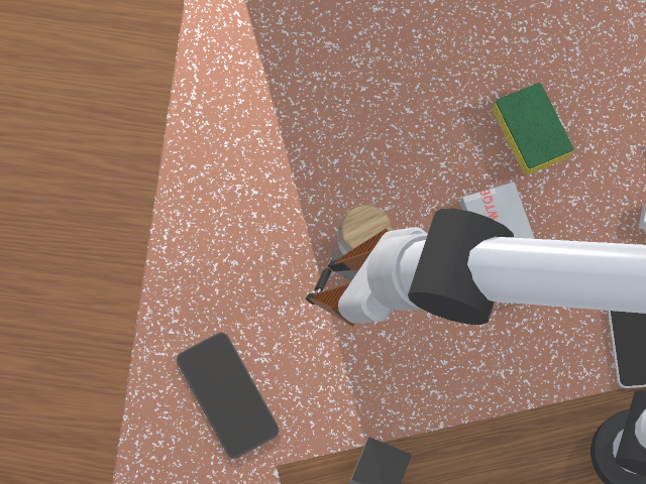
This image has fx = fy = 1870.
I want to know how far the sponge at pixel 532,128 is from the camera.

2.4 m.

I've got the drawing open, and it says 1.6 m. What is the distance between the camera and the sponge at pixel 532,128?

1.6 m.

